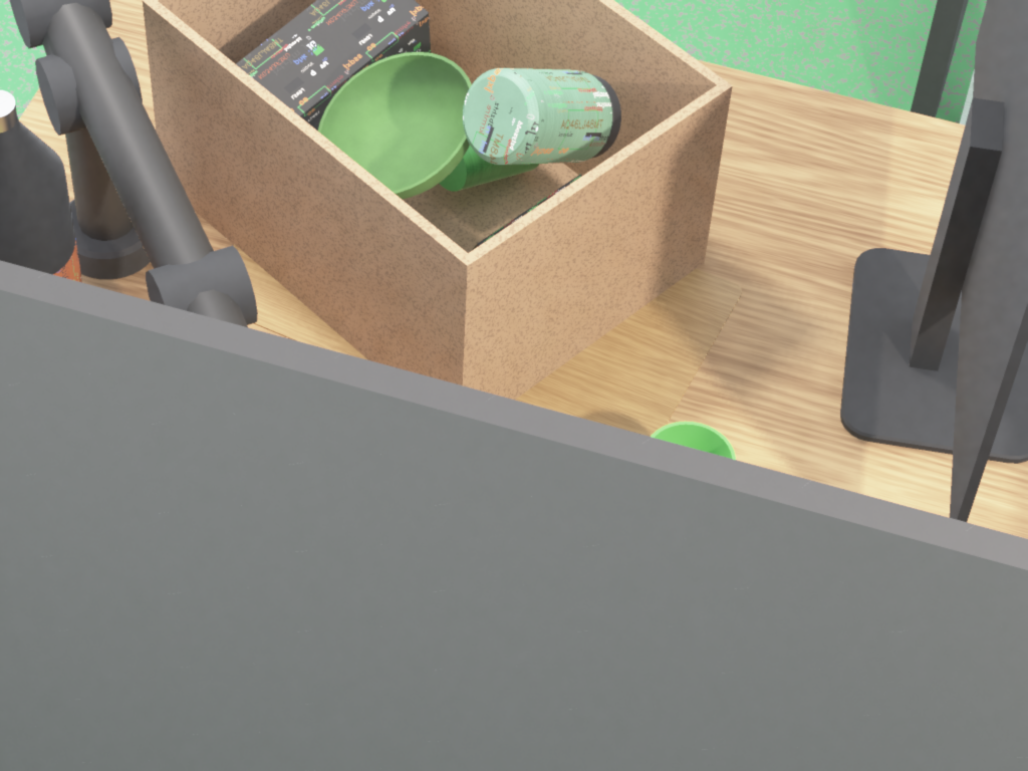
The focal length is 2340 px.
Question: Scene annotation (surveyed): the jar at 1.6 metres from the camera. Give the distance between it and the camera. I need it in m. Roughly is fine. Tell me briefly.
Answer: 1.6 metres.

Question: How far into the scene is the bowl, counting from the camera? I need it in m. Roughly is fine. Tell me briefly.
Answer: It's 1.7 metres away.

